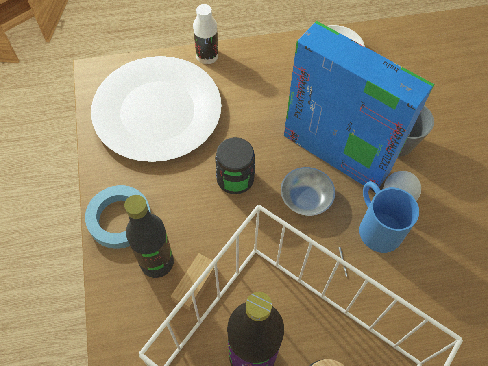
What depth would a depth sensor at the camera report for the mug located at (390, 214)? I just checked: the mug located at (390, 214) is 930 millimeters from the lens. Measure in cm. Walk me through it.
Distance = 93.0 cm (from the question)
There's nothing to calculate: the depth is 93.0 cm.
